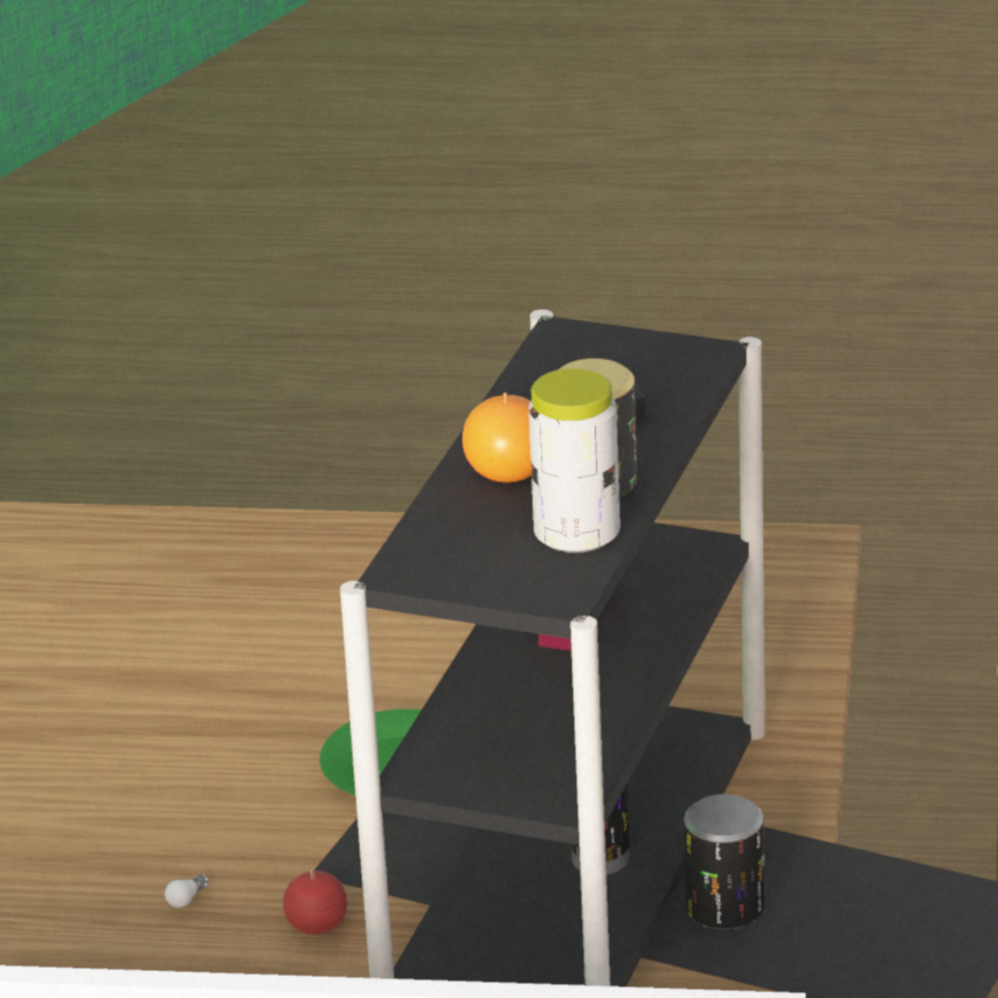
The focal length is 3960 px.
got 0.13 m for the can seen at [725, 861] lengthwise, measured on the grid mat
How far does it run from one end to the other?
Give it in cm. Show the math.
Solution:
Actual size = 13.0 cm, as given
So the length is 13.0 cm.
